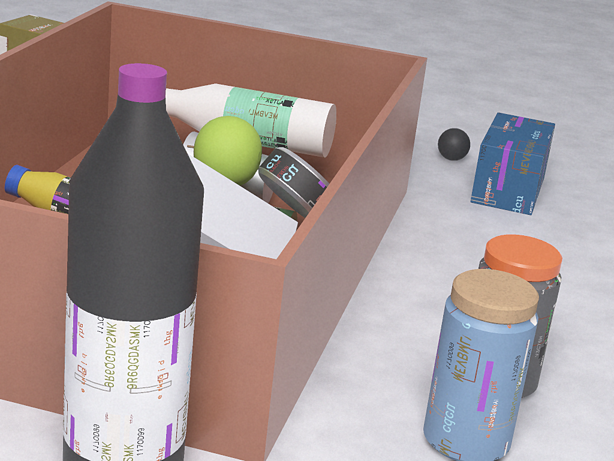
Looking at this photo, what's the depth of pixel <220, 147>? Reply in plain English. Its depth is about 1145 mm.
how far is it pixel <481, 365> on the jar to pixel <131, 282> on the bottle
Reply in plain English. Just about 286 mm.
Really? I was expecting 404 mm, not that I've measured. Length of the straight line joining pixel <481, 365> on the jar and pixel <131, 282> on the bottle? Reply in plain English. ~286 mm
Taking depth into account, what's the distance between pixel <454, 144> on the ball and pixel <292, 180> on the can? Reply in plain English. 425 mm or so.
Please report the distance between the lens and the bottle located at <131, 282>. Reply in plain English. Depth: 747 mm.
